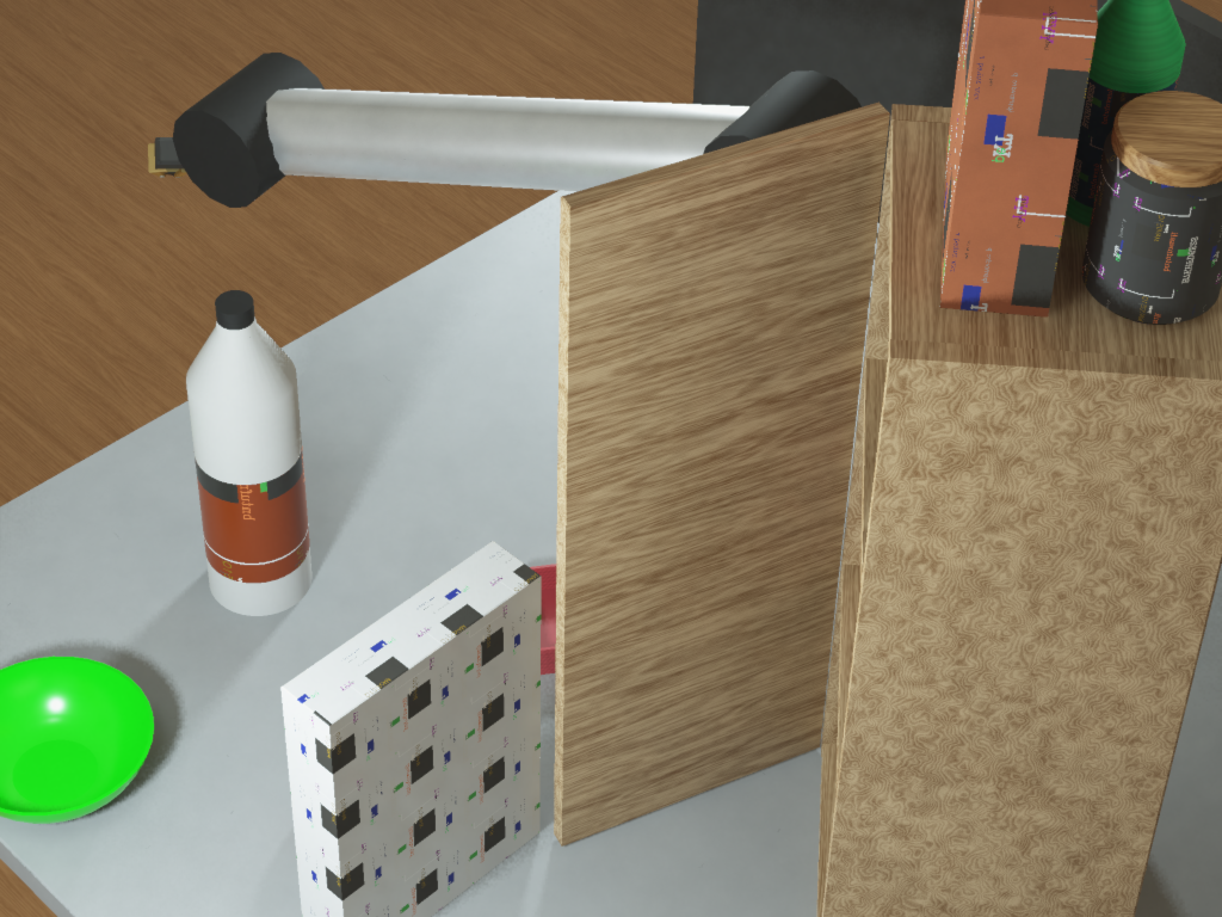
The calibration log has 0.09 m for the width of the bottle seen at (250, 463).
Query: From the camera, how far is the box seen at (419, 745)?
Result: The camera is 2.07 m from the box seen at (419, 745).
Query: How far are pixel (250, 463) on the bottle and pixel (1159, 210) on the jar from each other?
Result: It comes to 0.92 m.
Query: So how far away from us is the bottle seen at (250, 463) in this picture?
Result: 2.32 m.
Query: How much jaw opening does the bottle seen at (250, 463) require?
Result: No need to estimate: it's 0.09 m.
